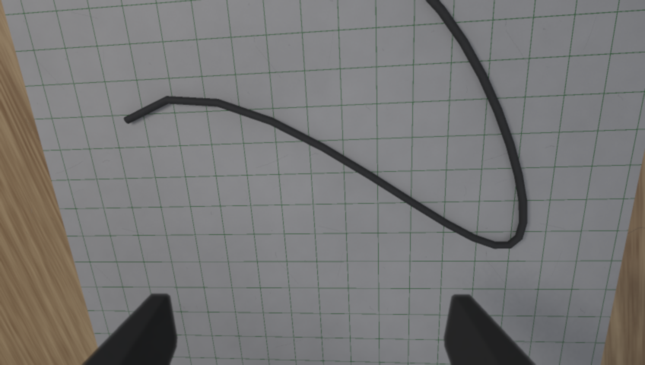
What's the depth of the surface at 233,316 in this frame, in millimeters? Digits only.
295
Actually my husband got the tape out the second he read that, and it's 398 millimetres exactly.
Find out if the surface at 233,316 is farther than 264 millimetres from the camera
Yes.
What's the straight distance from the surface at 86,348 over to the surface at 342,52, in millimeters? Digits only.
437
